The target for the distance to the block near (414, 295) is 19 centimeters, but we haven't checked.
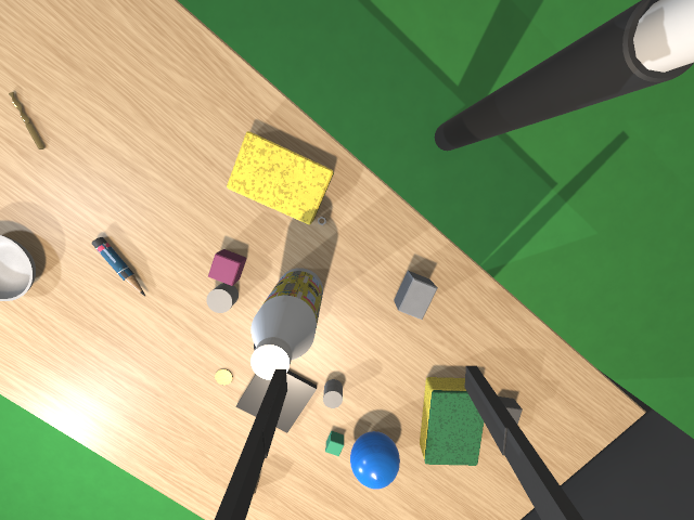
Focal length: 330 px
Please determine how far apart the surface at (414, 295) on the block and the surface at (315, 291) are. around 11.7 centimeters
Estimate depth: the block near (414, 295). around 39.1 centimeters
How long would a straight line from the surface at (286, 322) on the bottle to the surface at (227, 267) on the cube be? around 14.7 centimeters
